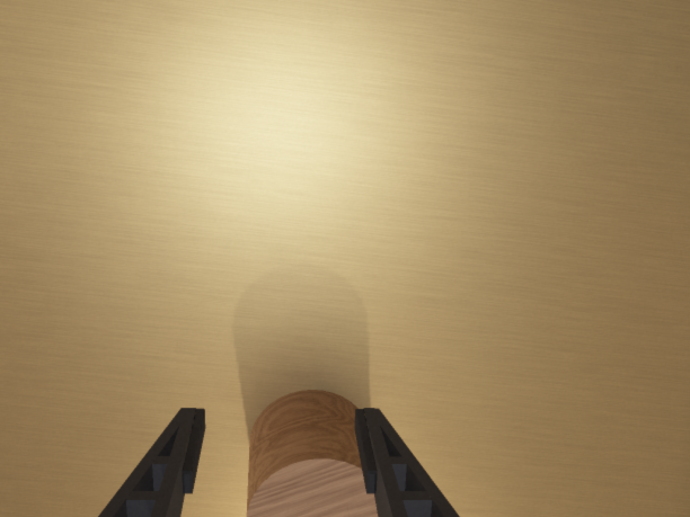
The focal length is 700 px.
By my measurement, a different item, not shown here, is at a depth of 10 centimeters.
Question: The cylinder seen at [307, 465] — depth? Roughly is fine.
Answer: Depth: 21 centimeters.

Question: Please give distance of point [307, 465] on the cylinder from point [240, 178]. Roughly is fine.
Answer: approx 9 centimeters

